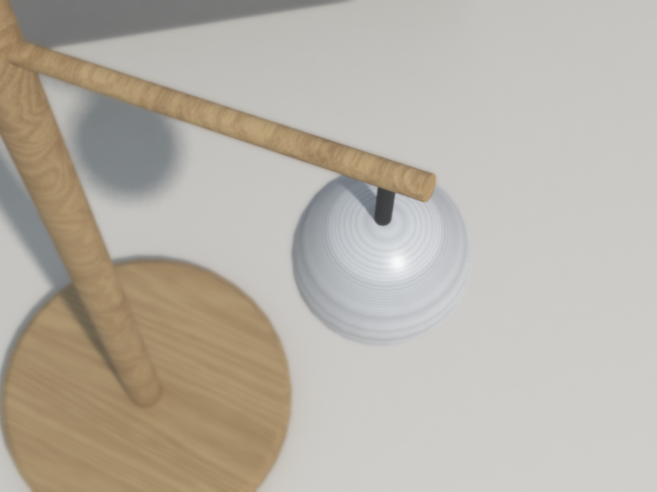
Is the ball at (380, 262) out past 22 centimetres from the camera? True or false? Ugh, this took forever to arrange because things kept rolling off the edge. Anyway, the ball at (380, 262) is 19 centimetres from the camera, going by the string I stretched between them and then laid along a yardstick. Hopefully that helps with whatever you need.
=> False.
